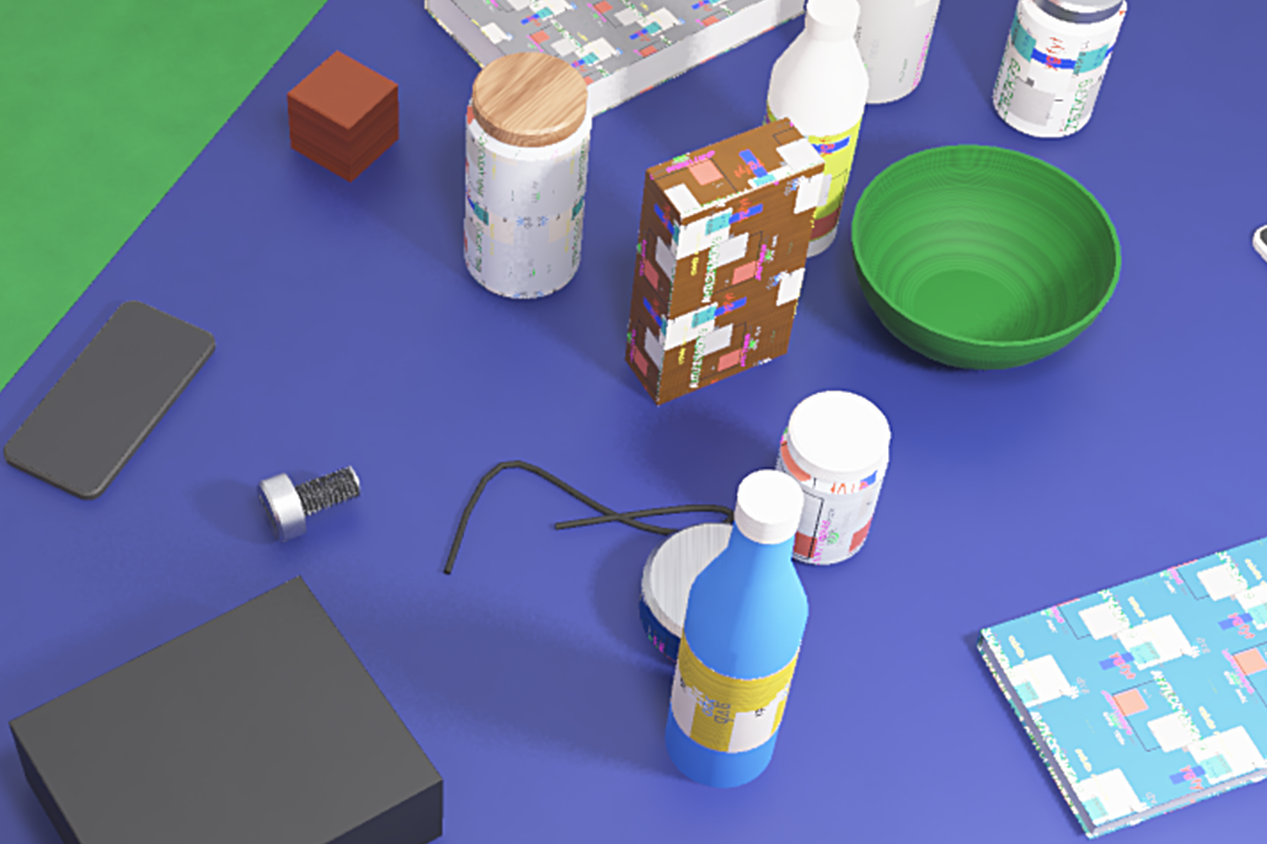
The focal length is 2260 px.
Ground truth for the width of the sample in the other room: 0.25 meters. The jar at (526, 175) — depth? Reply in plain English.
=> The jar at (526, 175) sits 1.32 meters from the camera.
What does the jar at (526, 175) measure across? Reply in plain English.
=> Measured across, the jar at (526, 175) comes to 0.07 meters.
